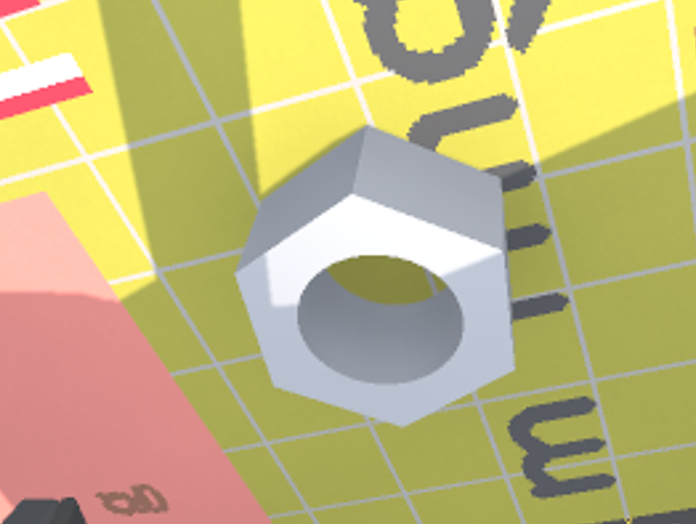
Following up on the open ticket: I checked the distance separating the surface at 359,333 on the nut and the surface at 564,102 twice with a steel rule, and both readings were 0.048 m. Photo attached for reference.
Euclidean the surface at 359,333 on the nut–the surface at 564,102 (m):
0.048
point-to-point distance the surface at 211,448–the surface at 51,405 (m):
0.031
